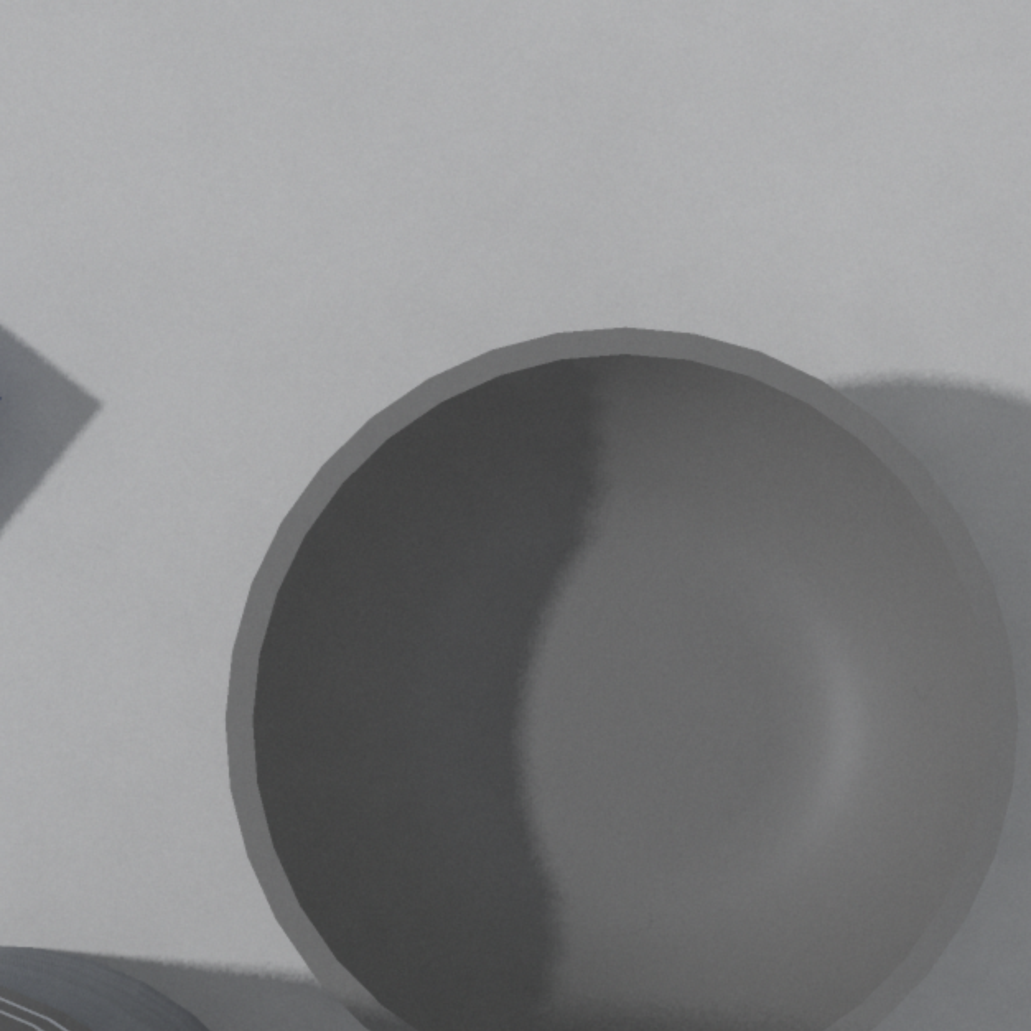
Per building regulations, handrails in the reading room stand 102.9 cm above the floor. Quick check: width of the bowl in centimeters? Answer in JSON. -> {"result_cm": 8.7}
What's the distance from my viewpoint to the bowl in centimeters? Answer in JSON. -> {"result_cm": 34.7}
